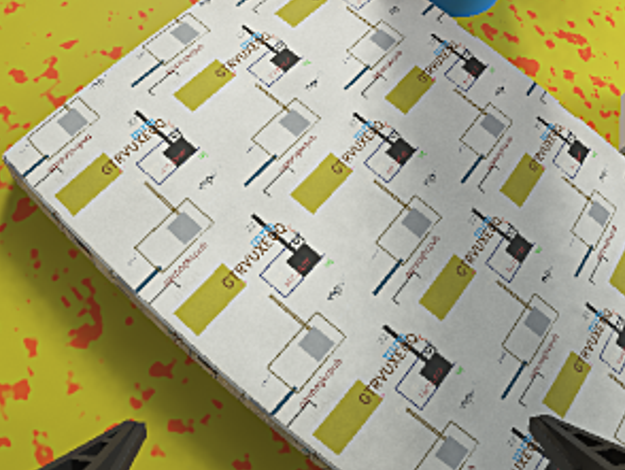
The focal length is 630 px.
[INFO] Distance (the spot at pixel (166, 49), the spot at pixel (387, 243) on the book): 9.8 centimetres
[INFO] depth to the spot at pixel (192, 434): 17.7 centimetres
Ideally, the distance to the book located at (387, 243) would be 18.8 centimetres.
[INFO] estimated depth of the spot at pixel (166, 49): 20.3 centimetres
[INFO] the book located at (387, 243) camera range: 19.3 centimetres
